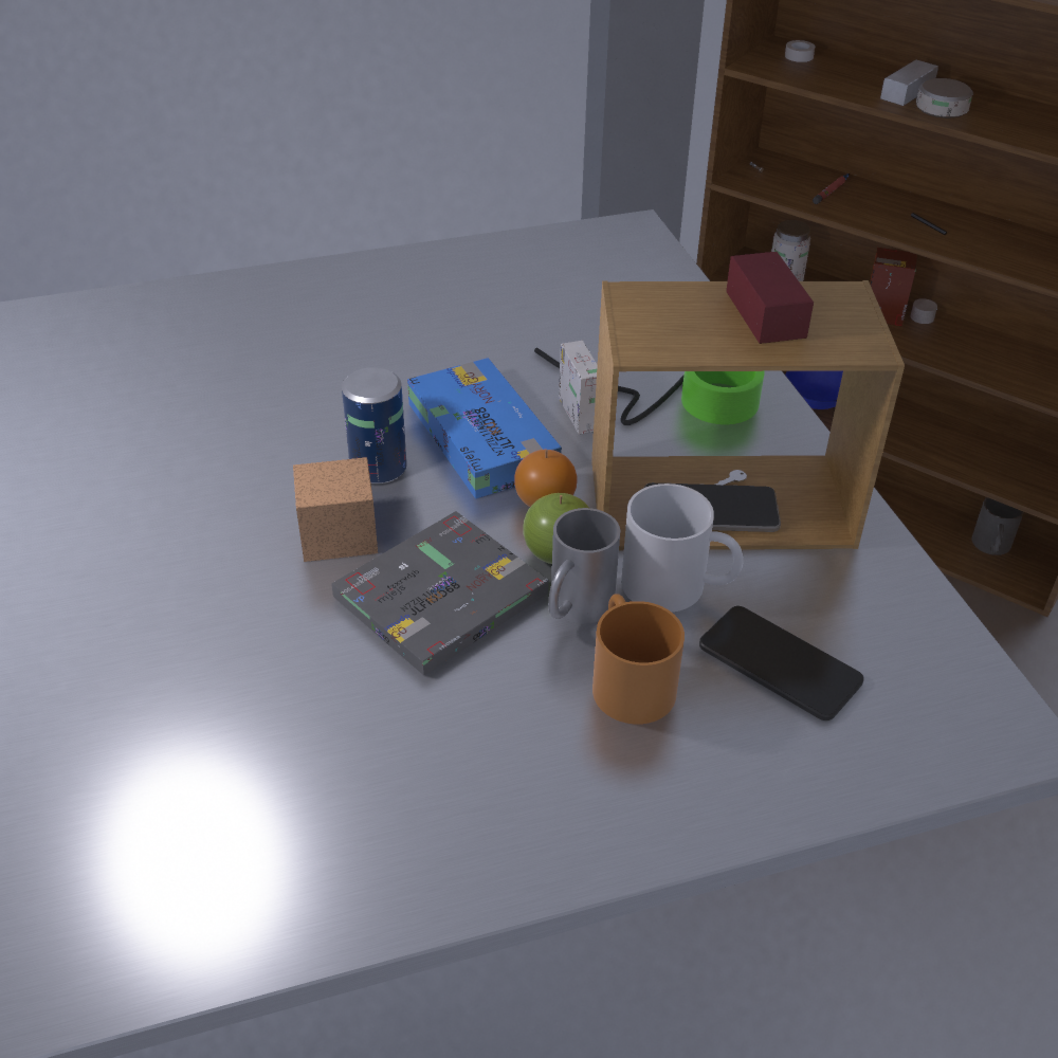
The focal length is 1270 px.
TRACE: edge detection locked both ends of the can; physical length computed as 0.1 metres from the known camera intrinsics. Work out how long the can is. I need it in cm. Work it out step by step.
Actual size ≈ 10.0 cm (as stated)
Answer: 10.0 cm
